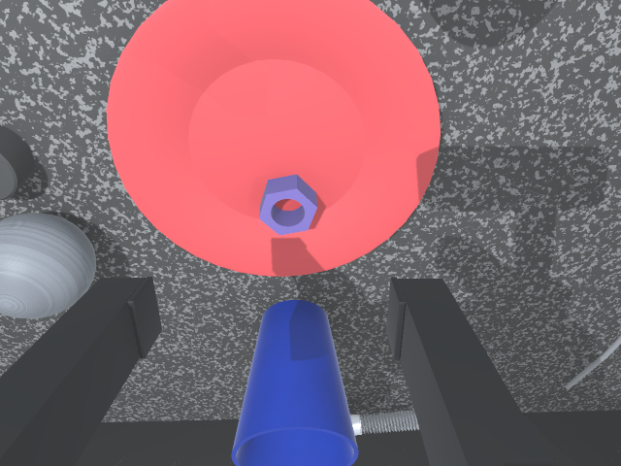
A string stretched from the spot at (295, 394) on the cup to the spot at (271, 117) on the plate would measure 16.9 centimetres.
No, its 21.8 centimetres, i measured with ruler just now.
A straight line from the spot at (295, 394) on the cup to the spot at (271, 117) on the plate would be 21.8 centimetres long.
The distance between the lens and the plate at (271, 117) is 28.8 centimetres.
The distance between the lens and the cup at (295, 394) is 32.2 centimetres.
